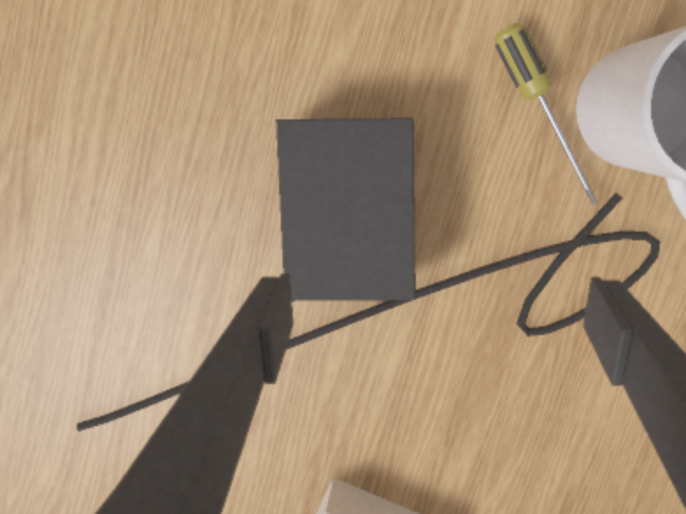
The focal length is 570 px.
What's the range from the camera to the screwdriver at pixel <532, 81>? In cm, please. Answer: 29 centimetres.
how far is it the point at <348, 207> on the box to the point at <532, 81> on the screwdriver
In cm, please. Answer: 12 centimetres.
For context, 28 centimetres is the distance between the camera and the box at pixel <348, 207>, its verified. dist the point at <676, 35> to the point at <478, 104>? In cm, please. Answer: 12 centimetres.
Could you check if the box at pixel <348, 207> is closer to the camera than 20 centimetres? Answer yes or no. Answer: No.
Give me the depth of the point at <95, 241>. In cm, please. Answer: 35 centimetres.
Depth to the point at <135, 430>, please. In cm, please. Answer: 38 centimetres.
